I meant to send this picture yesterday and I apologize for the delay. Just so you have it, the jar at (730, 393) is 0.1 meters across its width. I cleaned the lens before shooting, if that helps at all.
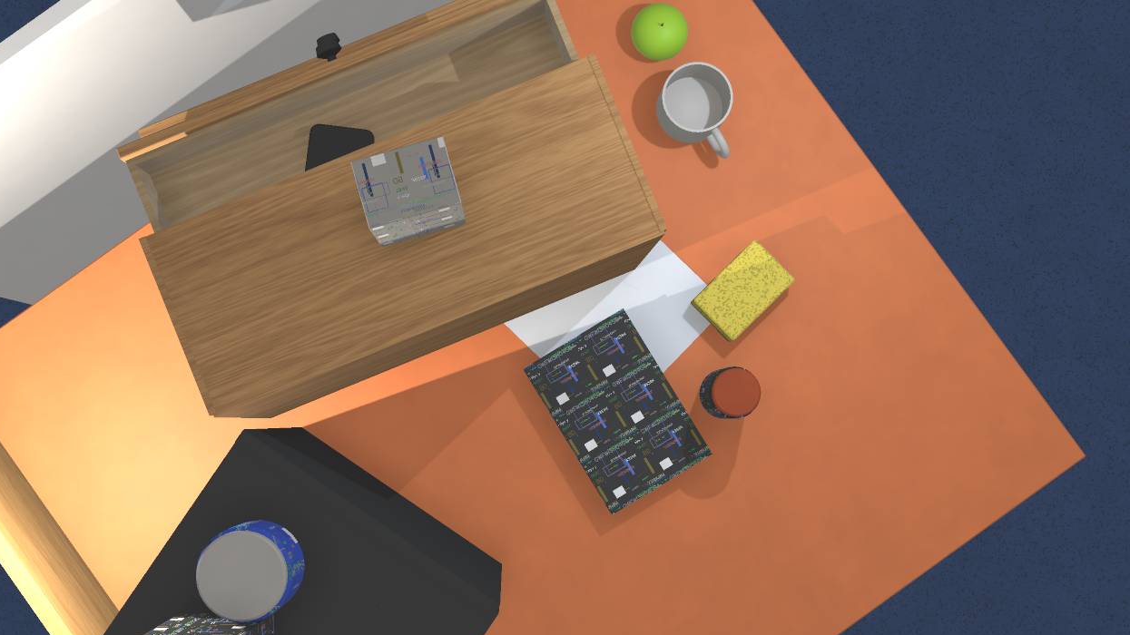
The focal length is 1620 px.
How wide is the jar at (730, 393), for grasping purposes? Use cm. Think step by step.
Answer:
Real size ≈ 10.0 cm (your figure)
So the width is 10.0 cm.
